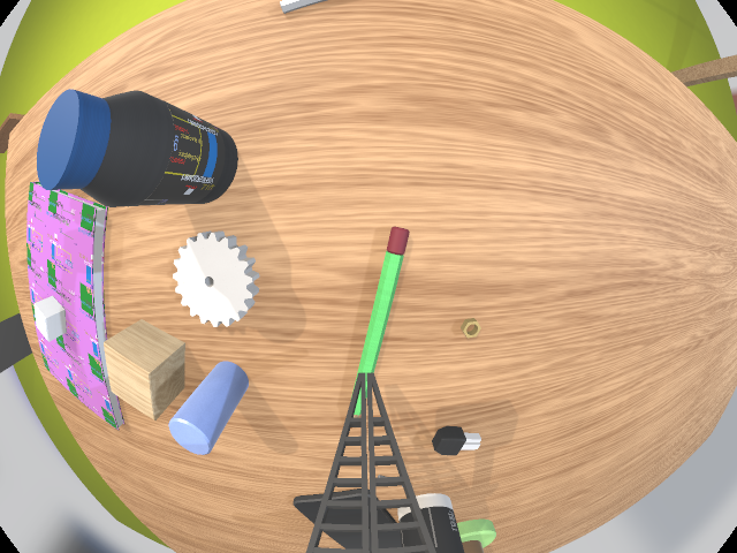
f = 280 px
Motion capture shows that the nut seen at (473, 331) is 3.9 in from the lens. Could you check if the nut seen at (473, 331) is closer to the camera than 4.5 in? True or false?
true
